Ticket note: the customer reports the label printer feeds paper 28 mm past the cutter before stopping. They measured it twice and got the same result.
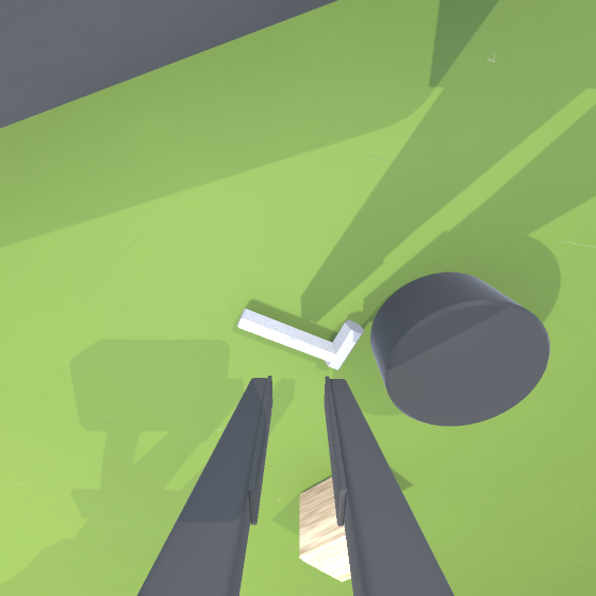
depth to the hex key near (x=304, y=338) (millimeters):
109
